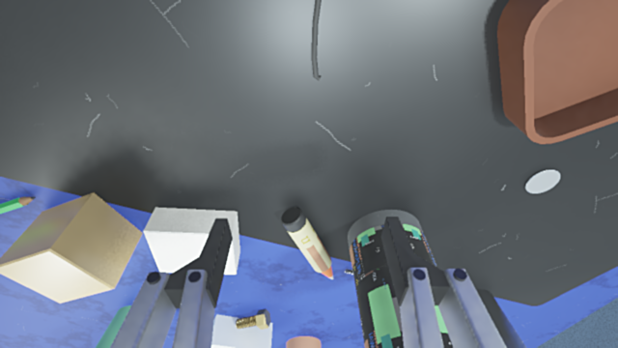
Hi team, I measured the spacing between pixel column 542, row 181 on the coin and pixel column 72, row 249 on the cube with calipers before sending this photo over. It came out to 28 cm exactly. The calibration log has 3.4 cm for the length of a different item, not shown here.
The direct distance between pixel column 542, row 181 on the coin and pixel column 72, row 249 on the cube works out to 28 cm.
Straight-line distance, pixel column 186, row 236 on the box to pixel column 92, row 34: 11 cm.
